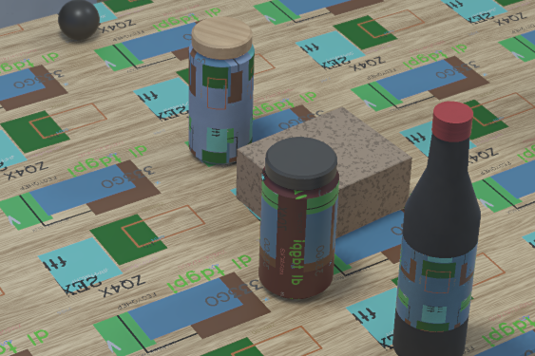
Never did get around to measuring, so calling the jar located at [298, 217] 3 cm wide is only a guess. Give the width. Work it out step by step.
Distance from the camera ≈ 136.1 cm
Edge pixels: (261, 216), (337, 219)
Span in the image = √((337 - 261)² + (219 - 216)²) = 76 px
Focal length ≈ 1650 px
True span = distance from the camera · span in the image / focal length = 136.1 · 76 / 1650 = 6.3 cm
